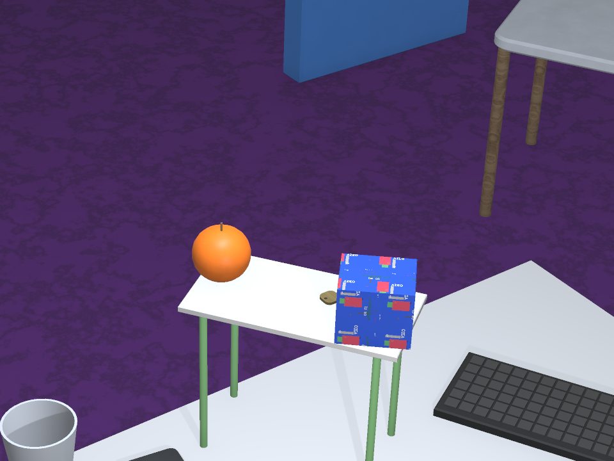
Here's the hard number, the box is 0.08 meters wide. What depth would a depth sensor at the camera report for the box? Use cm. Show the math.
Actual size ≈ 8.0 cm (given)
Edge pixels: (336, 298), (414, 304)
Apparent size = √((414 - 336)² + (304 - 298)²) = 78 px
Focal length ≈ 1490 px
Distance = focal length × actual size / apparent size = 1490 × 8.0 / 78 = 152.8 cm
